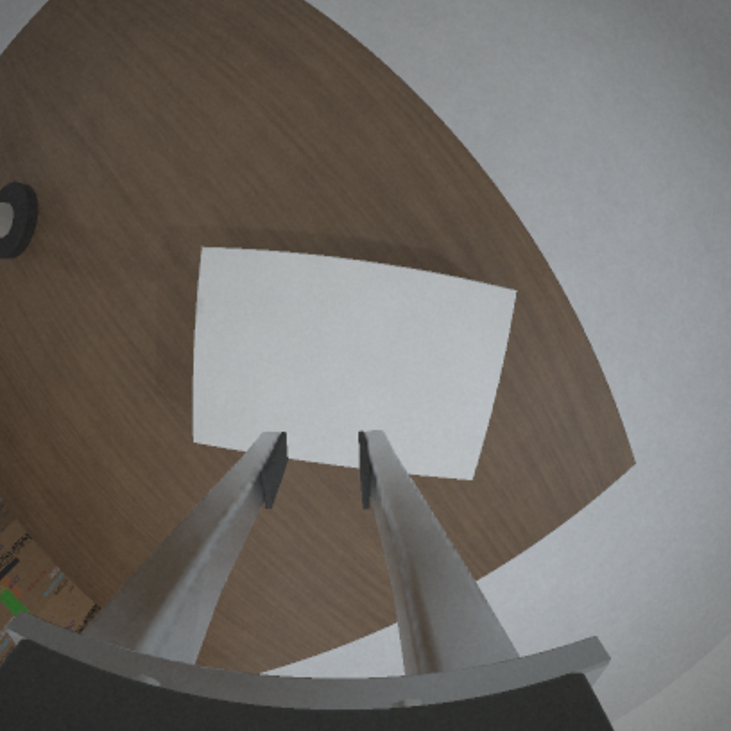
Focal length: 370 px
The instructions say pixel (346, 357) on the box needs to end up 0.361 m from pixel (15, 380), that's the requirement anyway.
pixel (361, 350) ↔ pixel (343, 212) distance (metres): 0.12
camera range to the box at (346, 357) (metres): 0.247
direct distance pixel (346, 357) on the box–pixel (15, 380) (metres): 0.412
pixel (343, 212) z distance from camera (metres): 0.28
